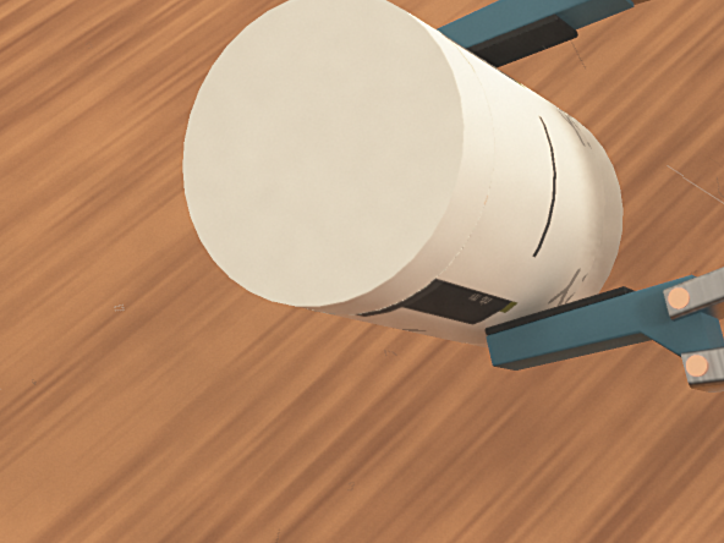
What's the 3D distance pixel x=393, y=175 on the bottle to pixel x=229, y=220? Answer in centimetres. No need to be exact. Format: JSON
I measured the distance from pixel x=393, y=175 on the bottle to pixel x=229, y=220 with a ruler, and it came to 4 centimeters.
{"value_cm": 4}
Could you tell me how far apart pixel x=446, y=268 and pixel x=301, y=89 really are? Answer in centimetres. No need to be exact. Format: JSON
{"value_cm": 5}
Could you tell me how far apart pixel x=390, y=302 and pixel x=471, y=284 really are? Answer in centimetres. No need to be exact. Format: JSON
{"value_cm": 2}
